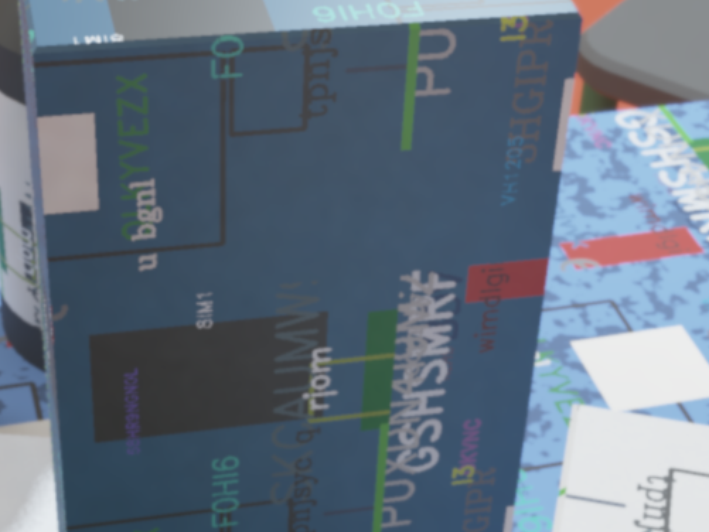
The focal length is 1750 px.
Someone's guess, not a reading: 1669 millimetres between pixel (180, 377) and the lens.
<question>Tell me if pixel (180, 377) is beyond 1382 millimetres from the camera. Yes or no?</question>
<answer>No.</answer>
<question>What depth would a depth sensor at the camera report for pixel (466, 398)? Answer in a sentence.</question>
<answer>It's about 321 millimetres away.</answer>
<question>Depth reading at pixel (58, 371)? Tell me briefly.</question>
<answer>Looks like 296 millimetres.</answer>
